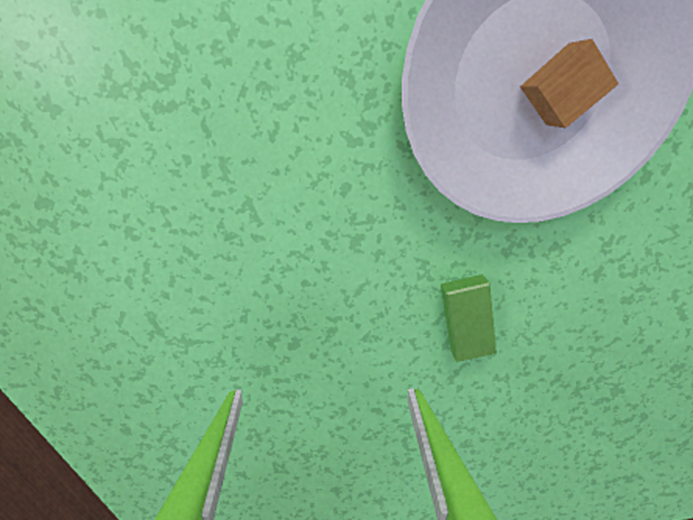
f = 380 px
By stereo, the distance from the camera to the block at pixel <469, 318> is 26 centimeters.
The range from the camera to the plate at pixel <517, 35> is 20 centimeters.
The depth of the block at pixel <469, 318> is 26 centimeters.
